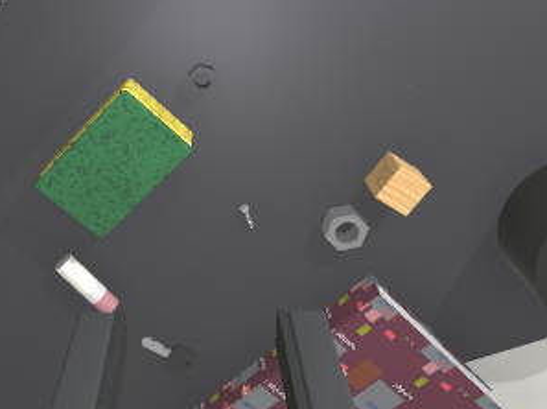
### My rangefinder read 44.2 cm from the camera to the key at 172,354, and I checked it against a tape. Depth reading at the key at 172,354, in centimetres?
44.2 cm

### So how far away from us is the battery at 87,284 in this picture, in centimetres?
around 39.3 cm

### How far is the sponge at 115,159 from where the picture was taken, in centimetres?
around 33.2 cm

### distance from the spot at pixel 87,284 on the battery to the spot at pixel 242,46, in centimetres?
around 19.4 cm

